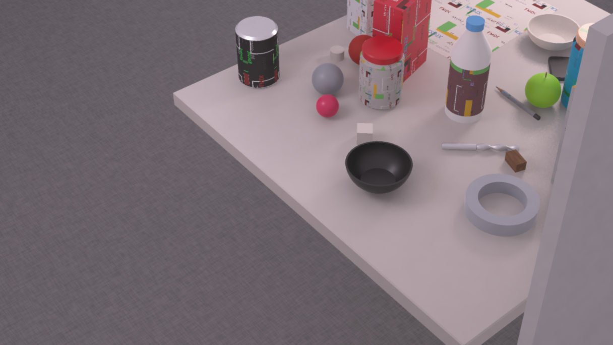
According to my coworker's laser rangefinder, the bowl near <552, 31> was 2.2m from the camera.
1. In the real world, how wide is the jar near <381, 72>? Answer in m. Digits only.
0.09
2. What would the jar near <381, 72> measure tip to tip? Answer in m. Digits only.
0.16
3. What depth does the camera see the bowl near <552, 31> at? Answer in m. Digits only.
2.2
